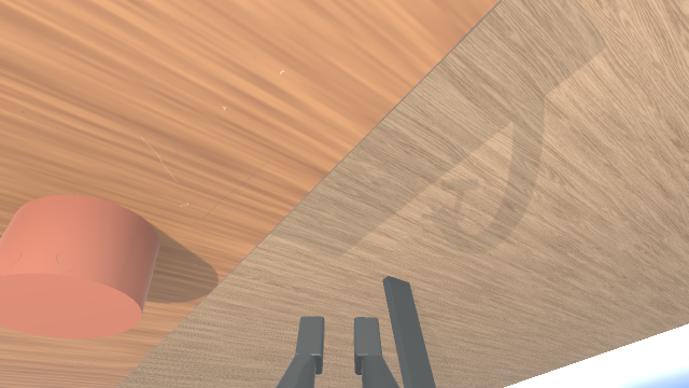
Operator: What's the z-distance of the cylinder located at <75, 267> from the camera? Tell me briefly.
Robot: I'd say 131mm.
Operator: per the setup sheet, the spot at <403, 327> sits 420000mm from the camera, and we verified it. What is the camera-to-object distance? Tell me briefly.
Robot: Roughly 1814mm. The 420000mm figure must have the wrong number or unit.
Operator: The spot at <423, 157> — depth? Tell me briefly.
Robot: Estimated at 1357mm.
